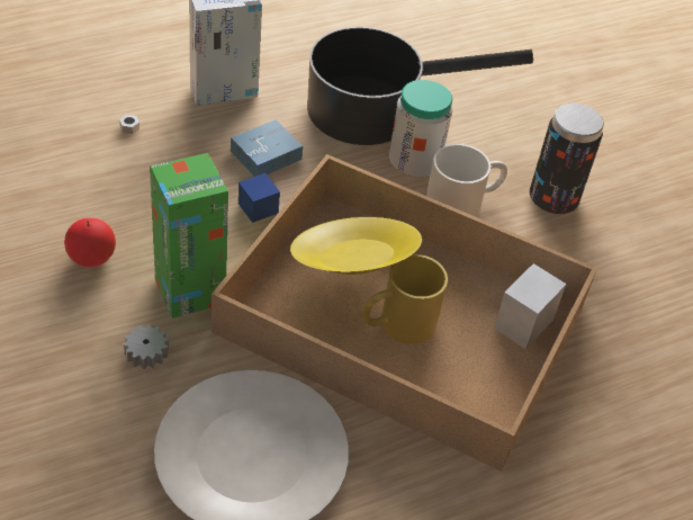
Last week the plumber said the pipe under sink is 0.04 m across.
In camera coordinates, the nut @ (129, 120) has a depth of 1.67 m.
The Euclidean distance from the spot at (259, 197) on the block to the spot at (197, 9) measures 0.29 m.
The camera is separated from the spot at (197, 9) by 1.59 m.
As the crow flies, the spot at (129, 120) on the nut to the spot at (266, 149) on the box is 0.22 m.
